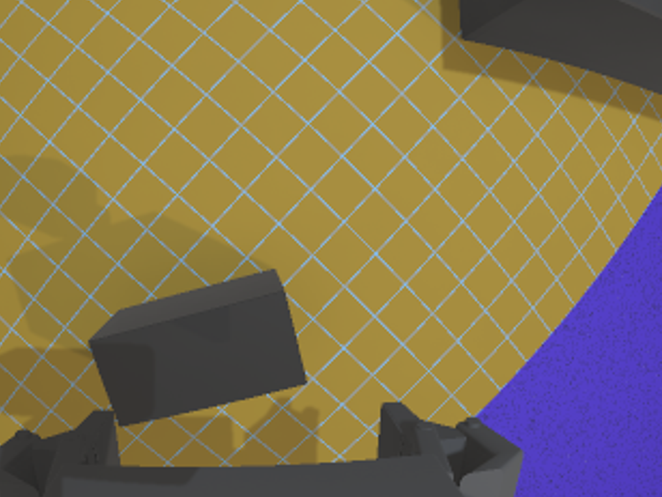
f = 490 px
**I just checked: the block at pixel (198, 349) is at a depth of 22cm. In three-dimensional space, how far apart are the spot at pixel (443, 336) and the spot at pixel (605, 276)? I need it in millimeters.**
1314 millimeters

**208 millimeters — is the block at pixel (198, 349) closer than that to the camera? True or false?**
false

